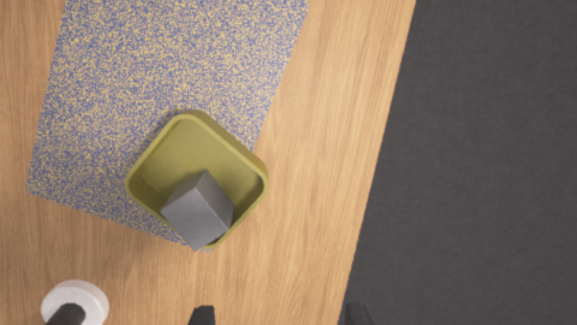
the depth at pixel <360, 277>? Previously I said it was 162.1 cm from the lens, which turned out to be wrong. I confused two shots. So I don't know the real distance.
Approximately 147.2 cm.
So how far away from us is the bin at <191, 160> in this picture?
Looks like 44.4 cm.
